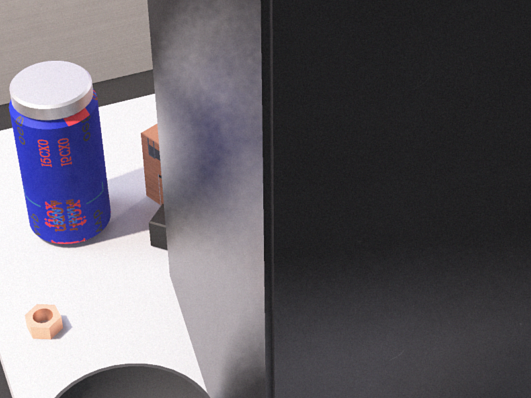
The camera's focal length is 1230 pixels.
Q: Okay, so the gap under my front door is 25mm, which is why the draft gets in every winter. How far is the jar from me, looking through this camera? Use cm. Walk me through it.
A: Real size ≈ 15.8 cm
Endpoints: (48, 61), (70, 243)
Apparent size = √((70 − 48)² + (243 − 61)²) = 183 px
Distance = focal length × real size / apparent size = 1230 × 15.8 / 183 = 106.2 cm
